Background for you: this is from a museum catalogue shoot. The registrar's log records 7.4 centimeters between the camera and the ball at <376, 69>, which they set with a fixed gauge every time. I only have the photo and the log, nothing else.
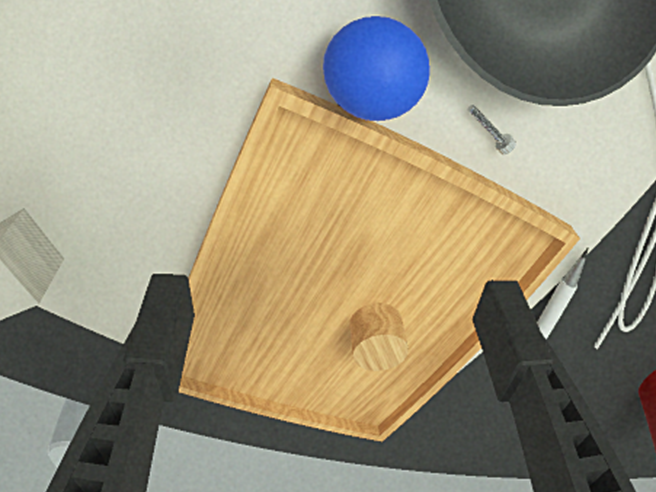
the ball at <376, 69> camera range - 7.4 centimeters.
